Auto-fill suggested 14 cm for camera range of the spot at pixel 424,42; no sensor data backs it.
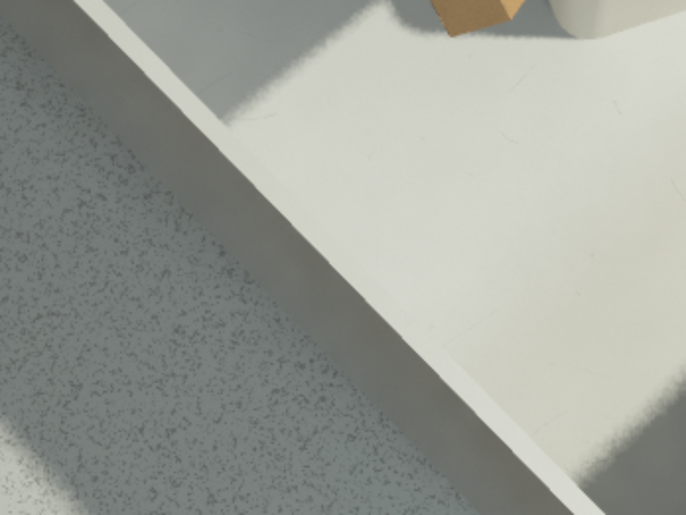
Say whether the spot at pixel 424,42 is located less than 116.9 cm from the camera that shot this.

yep

